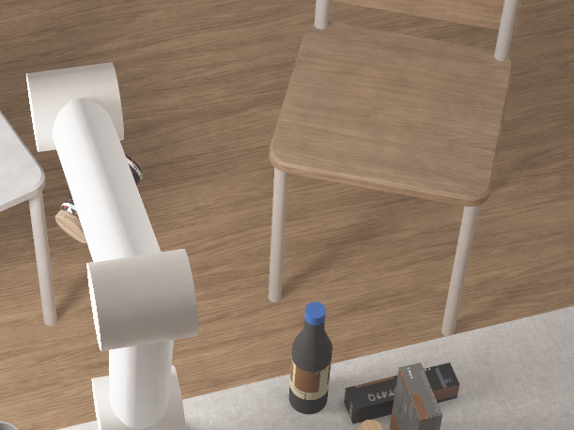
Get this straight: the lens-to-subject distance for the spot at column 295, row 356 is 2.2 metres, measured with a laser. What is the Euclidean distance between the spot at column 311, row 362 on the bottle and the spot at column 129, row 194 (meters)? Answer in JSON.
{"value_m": 0.4}
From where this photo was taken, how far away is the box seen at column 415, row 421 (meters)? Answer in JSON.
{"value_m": 2.1}
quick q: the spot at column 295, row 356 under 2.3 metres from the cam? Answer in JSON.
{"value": true}
